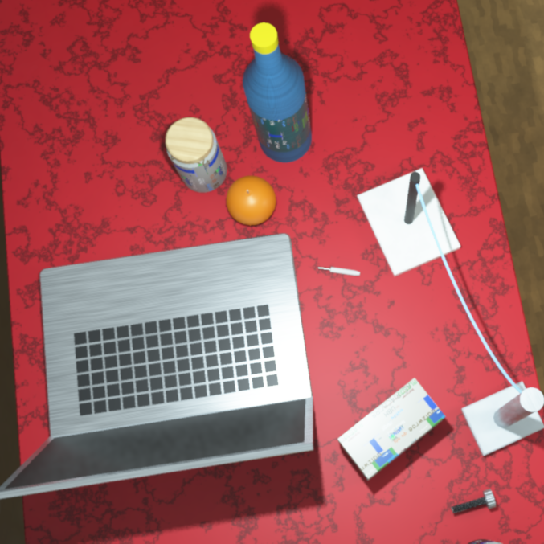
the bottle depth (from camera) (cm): 113.1
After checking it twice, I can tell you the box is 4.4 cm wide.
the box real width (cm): 4.4
